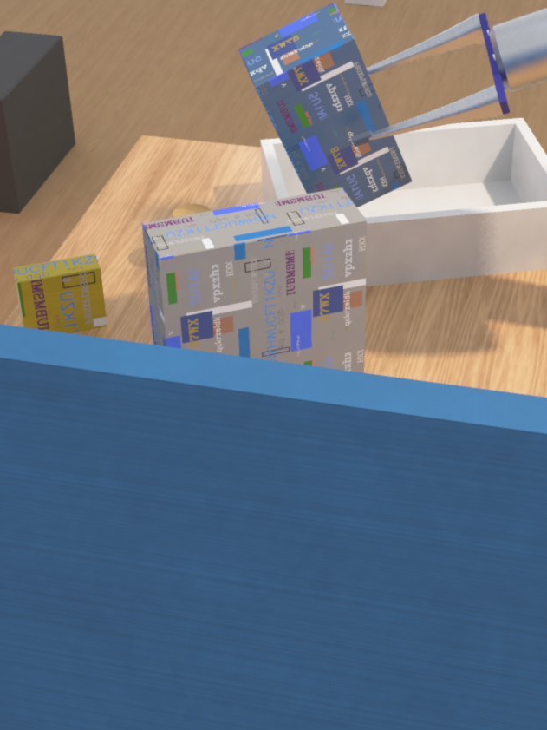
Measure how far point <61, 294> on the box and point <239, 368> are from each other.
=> approx. 87.5 cm
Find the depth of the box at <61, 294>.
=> approx. 134.6 cm
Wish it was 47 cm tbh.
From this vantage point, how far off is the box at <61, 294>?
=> approx. 134.6 cm
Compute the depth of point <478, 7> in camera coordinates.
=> approx. 413.2 cm
